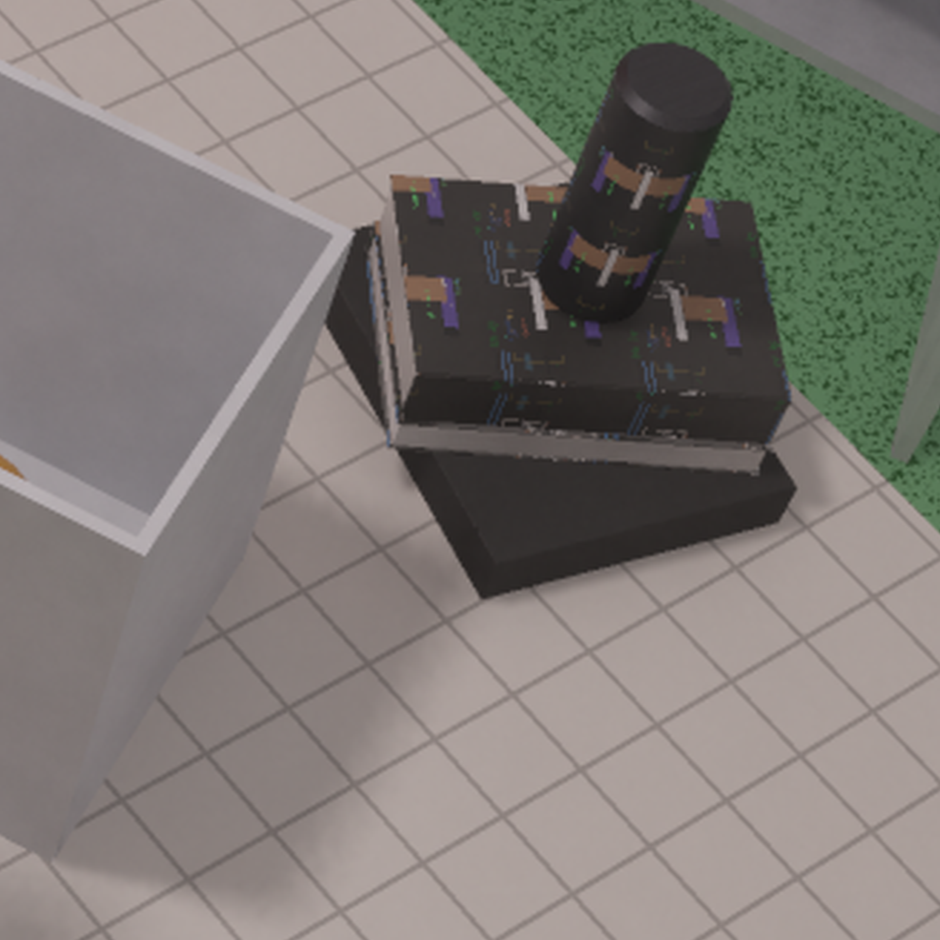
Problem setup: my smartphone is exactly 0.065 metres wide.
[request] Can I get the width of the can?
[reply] 0.05 metres
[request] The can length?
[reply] 0.13 metres
